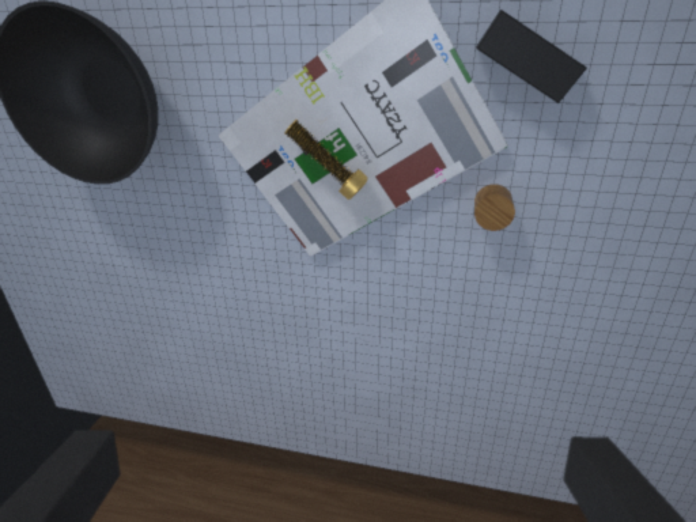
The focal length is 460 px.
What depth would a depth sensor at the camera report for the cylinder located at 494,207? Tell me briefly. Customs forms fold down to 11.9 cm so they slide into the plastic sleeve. 35.3 cm, roughly.
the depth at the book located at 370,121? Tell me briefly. Estimated at 35.8 cm.
